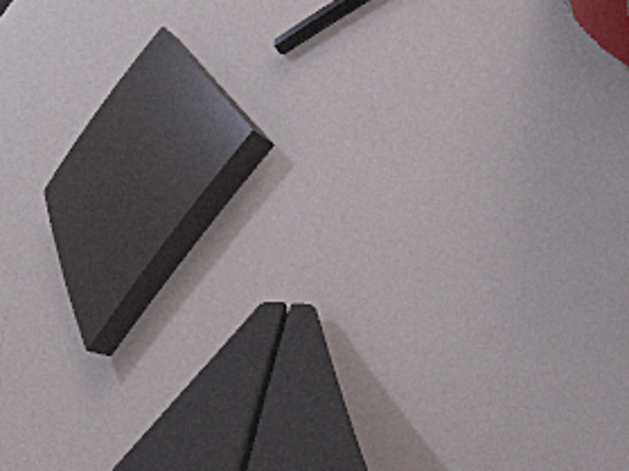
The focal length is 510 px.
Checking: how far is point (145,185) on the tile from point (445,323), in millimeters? Estimated: 85 millimetres.
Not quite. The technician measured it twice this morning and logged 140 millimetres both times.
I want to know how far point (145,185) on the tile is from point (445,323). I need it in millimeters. It's 140 millimetres, as stated.
